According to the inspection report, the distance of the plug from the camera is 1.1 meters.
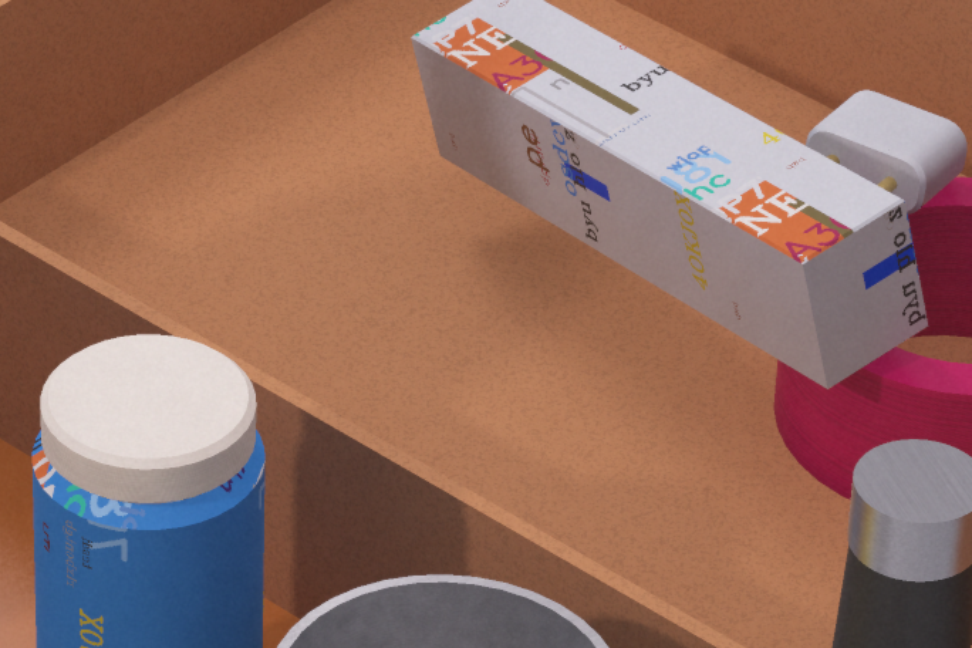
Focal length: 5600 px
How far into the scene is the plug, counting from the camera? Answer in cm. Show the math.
Distance from the camera ~ 110.0 cm (given)
No estimate is needed, so the answer is 110.0 cm.
